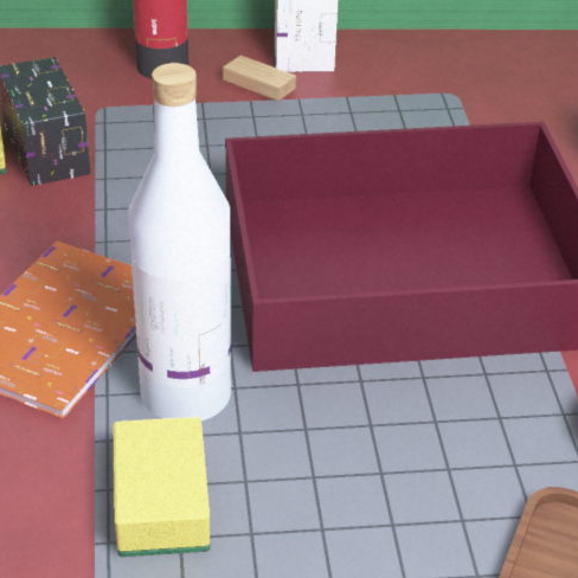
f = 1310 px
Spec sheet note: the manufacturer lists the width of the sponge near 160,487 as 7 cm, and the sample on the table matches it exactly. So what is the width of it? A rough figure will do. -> 7 cm
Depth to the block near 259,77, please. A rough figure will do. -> 152 cm
